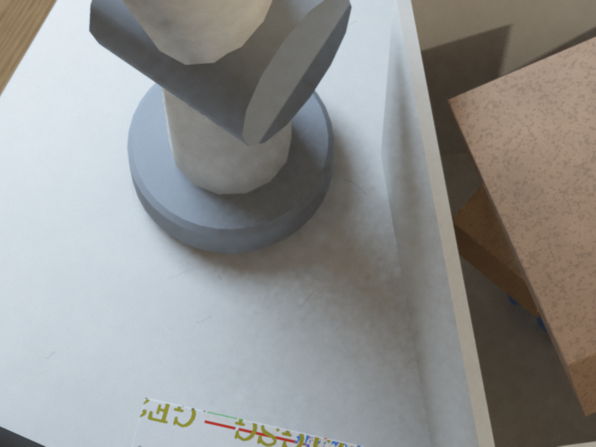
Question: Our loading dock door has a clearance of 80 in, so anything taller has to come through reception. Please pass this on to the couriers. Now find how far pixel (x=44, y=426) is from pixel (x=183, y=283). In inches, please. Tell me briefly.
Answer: ~5.3 in

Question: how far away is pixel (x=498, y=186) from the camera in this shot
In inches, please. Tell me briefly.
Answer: It's roughly 41.4 in from the lens.

